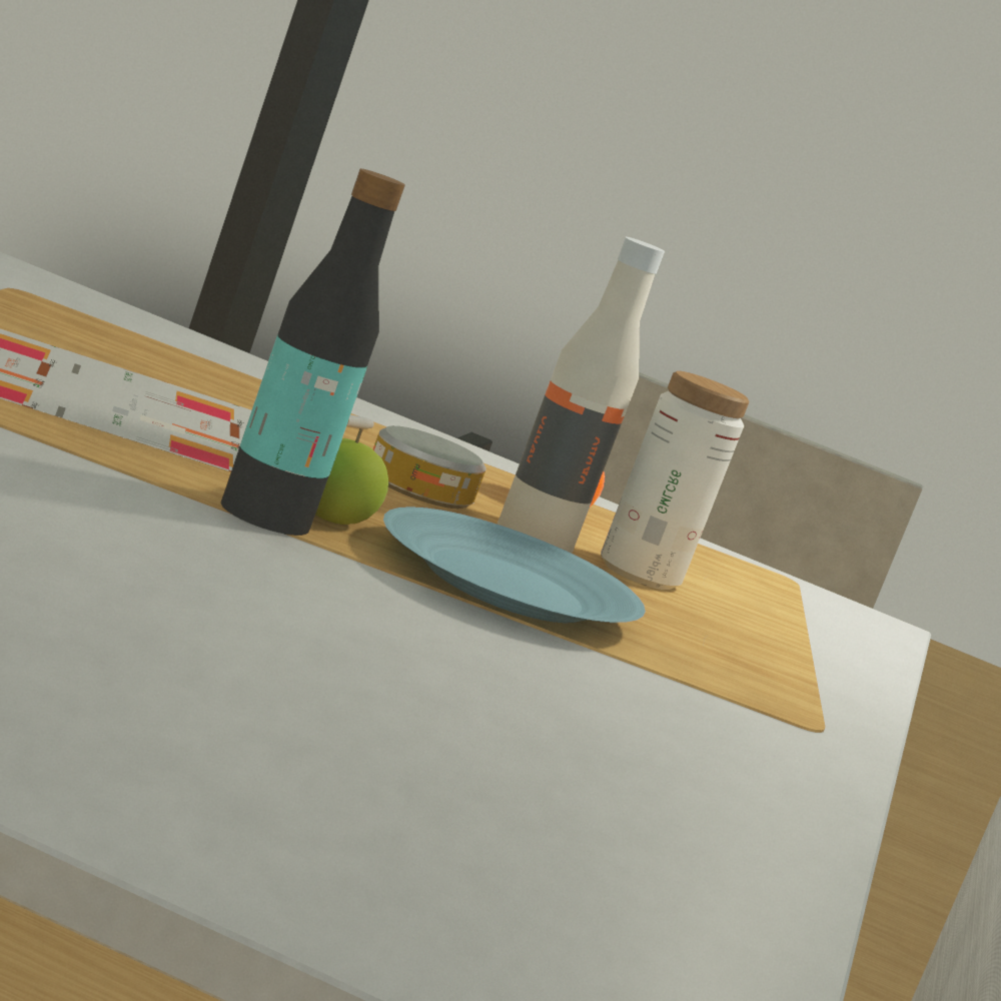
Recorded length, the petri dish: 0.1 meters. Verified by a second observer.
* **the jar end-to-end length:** 0.16 meters
